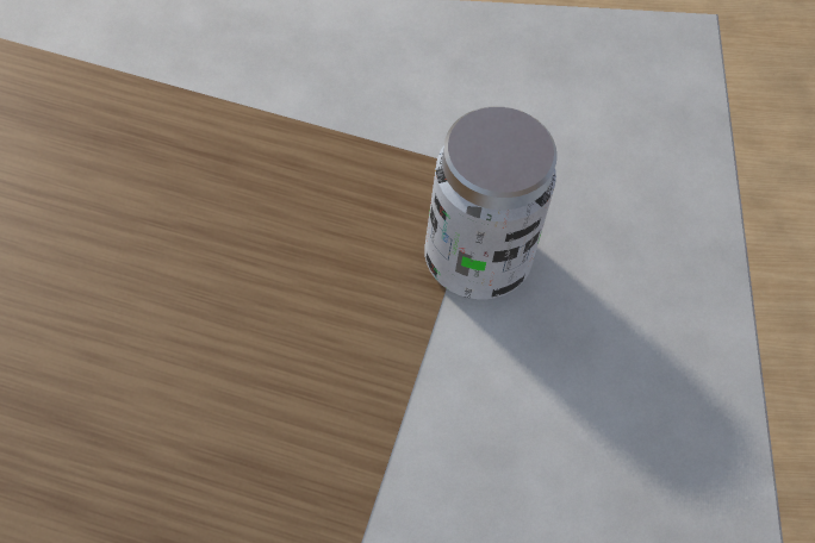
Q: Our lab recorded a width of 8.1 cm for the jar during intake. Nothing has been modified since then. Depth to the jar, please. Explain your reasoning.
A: Actual size ≈ 8.1 cm, as given
Edges: (432, 193), (546, 212)
Apparent size = sqrt((546 - 432)^2 + (212 - 193)^2) = 116 px
Focal length ≈ 1230 px
Depth = focal length * actual size / apparent size = 1230 * 8.1 / 116 = 85.9 cm
